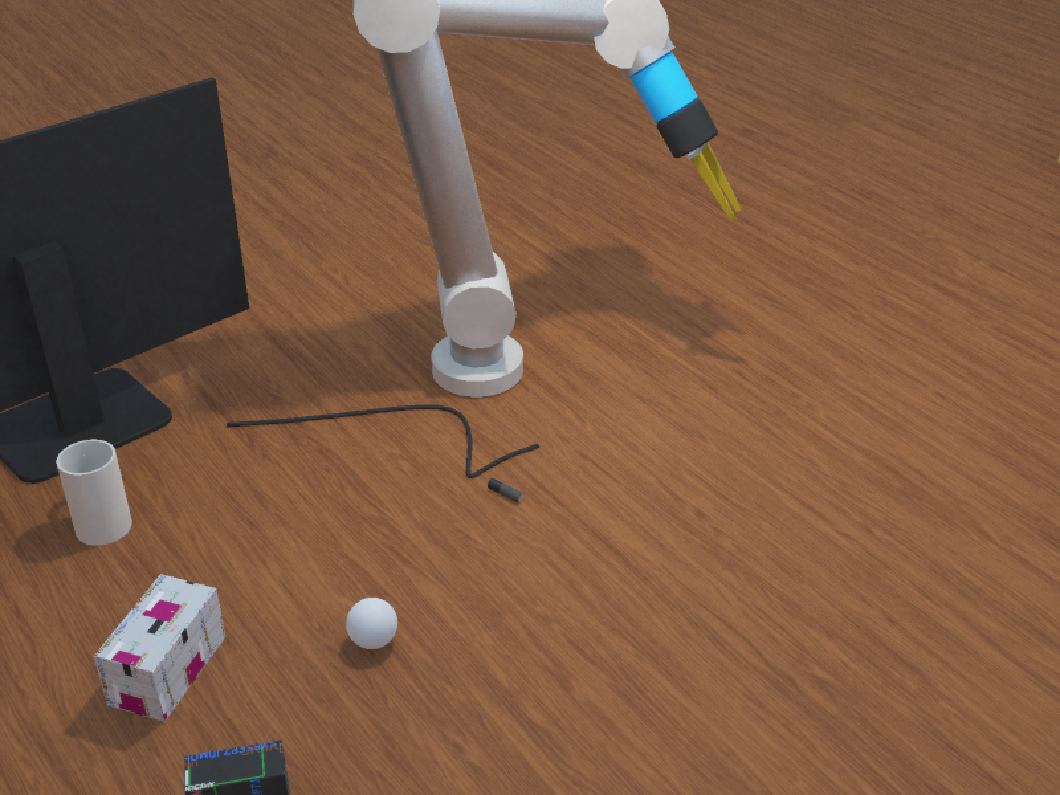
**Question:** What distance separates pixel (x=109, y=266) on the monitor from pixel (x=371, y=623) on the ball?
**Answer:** 0.64 m

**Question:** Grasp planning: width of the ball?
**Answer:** 0.05 m

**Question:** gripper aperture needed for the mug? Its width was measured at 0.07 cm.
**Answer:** It looks closer to 0.07 m, so I'd double-check that 0.07 cm.

